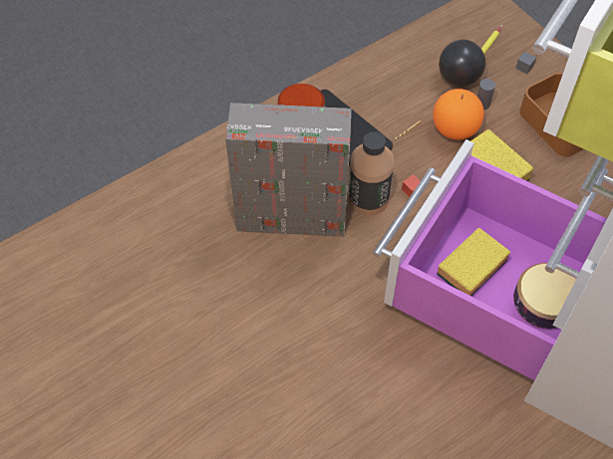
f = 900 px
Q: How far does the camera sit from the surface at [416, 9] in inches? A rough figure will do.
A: 110 in, roughly.
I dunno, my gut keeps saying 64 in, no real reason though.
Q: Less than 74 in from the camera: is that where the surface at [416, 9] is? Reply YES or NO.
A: NO.
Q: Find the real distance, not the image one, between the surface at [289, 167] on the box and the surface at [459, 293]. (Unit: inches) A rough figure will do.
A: Just about 10 in.
